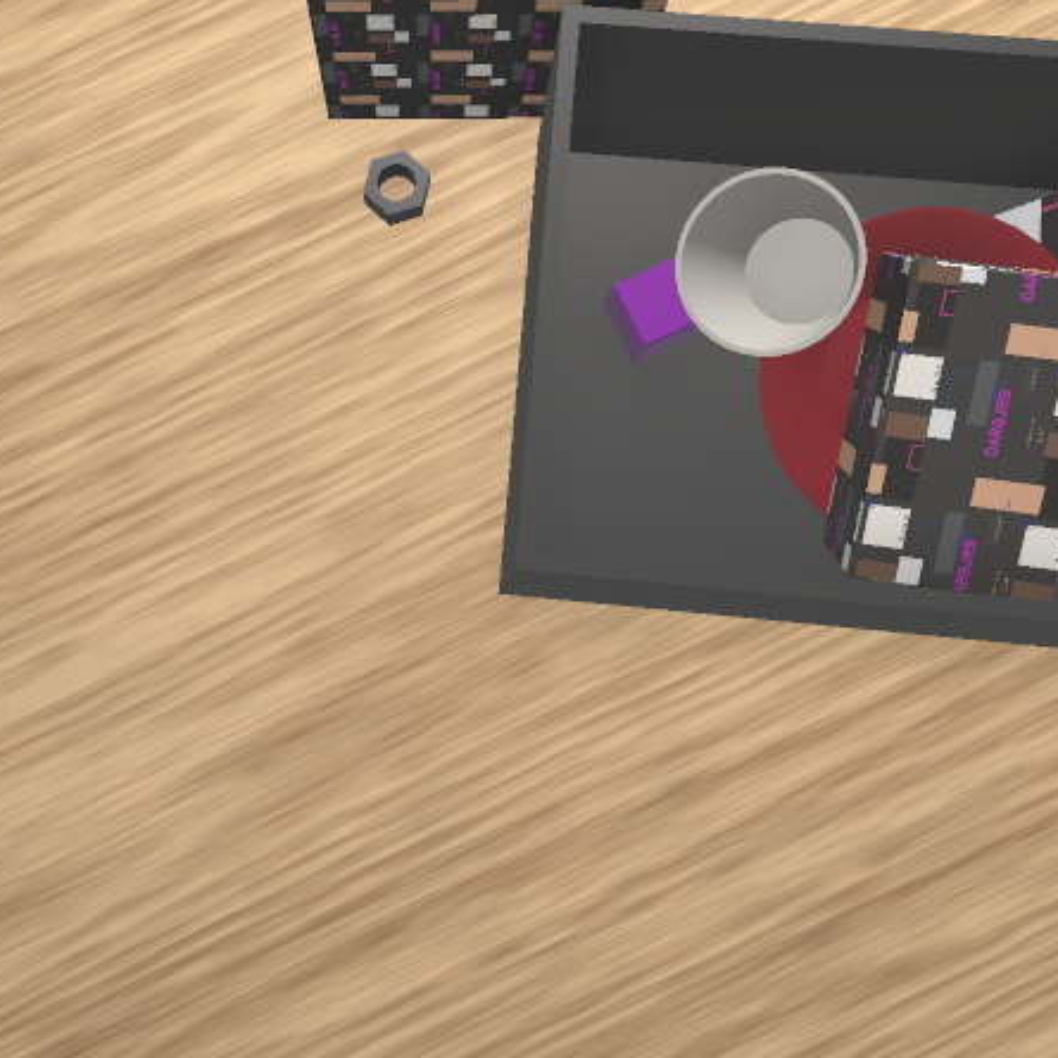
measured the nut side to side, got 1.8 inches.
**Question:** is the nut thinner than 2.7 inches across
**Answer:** Yes

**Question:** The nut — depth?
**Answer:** 38.5 inches

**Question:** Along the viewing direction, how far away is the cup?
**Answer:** 32.6 inches

